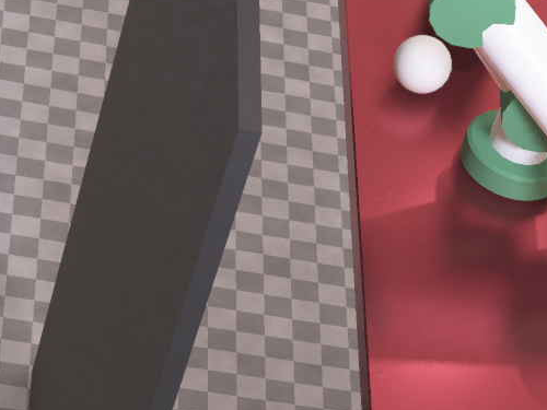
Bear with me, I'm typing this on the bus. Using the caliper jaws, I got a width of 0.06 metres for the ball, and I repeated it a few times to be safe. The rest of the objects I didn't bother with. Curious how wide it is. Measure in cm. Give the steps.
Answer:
Physical size = 6.0 cm (as stated)
There's nothing to calculate: the width is 6.0 cm.
